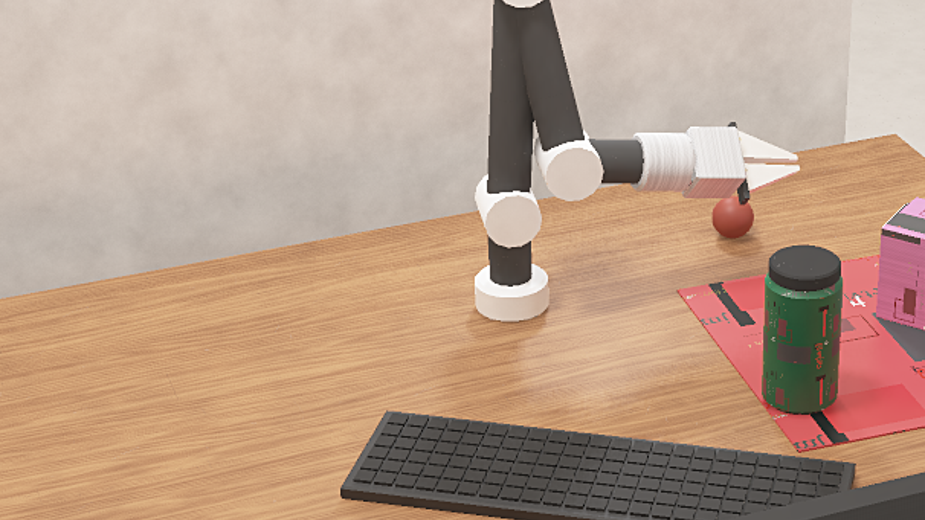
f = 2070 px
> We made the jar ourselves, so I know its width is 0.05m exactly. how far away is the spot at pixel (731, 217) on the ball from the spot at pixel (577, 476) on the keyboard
0.36m
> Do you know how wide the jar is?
0.05m
